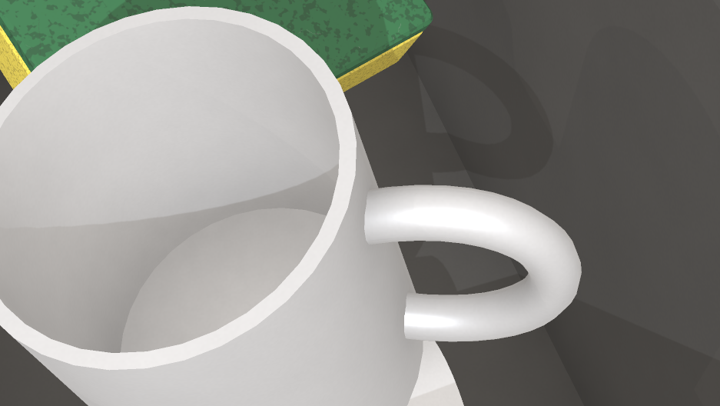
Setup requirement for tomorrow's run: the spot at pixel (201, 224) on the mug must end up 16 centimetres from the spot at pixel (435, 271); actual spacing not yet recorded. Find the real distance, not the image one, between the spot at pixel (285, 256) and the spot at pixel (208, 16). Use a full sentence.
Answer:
The vector from the spot at pixel (285, 256) to the spot at pixel (208, 16) has a length of 7.7 centimetres.
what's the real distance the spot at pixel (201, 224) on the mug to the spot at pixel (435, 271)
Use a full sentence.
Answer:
A straight line from the spot at pixel (201, 224) on the mug to the spot at pixel (435, 271) would be 13.2 centimetres long.
